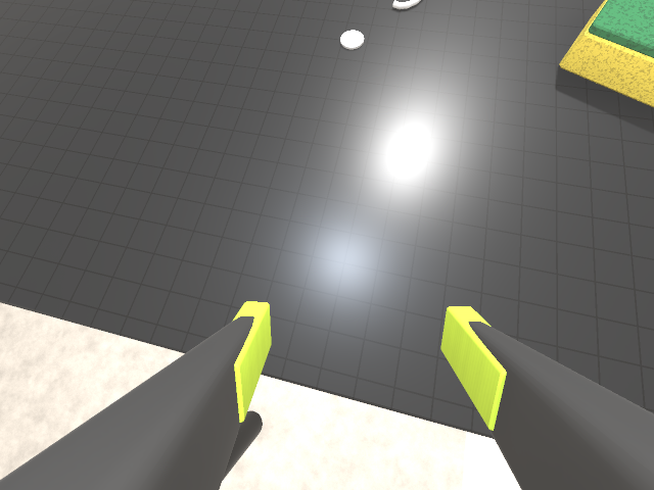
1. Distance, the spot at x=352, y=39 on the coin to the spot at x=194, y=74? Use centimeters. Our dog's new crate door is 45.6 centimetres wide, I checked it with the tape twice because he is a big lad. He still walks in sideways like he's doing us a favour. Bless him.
15
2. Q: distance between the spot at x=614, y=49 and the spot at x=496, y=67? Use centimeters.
7.5
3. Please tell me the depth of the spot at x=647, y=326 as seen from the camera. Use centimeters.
16.5
